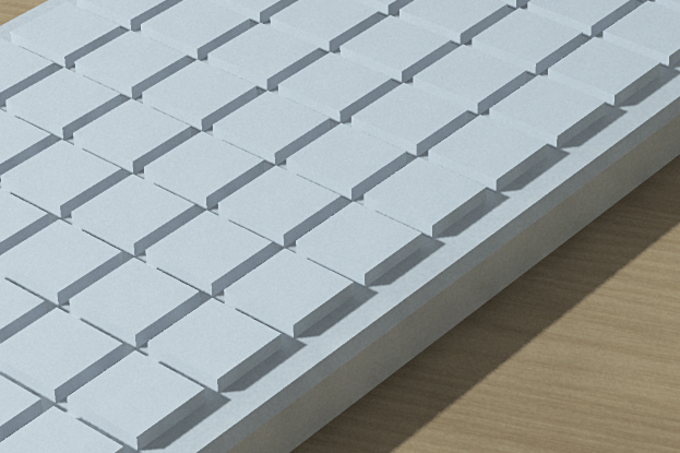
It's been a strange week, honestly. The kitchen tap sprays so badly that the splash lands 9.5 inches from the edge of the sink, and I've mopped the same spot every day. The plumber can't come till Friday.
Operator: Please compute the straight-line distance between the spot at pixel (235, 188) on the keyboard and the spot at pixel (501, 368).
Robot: 2.4 inches.
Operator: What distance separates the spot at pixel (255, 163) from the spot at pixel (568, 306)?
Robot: 2.5 inches.
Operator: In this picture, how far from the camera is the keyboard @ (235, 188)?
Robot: 17.2 inches.
